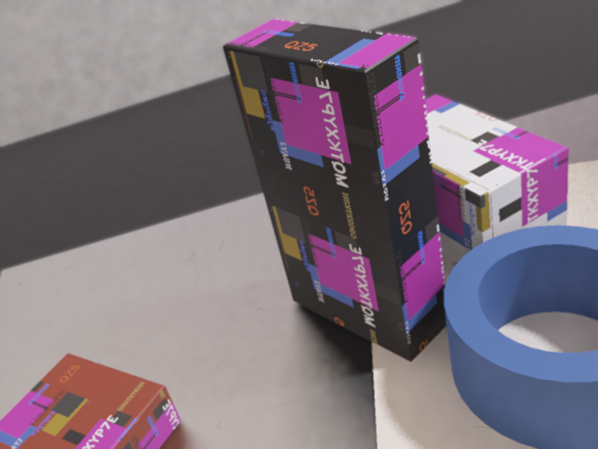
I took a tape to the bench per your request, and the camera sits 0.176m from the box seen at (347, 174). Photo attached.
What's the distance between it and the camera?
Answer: 0.176m
